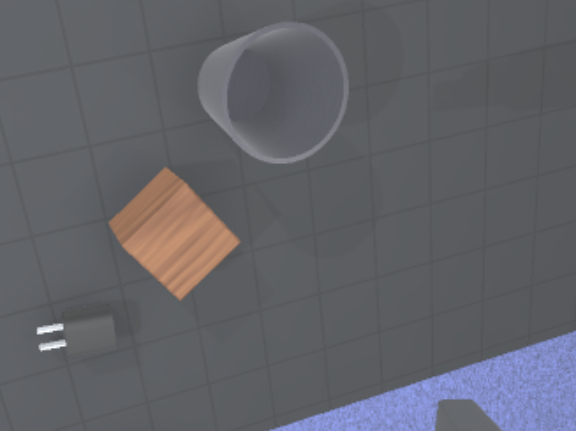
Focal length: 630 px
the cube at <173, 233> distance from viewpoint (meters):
0.38
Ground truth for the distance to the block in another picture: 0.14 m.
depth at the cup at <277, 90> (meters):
0.42
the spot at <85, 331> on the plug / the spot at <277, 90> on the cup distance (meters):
0.2
